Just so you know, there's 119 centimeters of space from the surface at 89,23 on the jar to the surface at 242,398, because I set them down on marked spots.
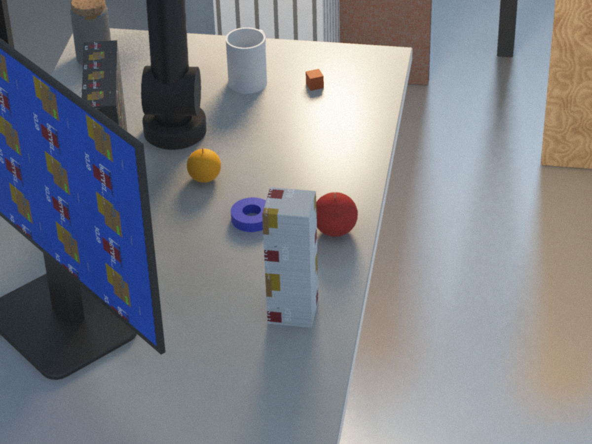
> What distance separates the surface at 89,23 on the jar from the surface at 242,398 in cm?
119 centimeters
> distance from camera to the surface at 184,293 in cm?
307 centimeters
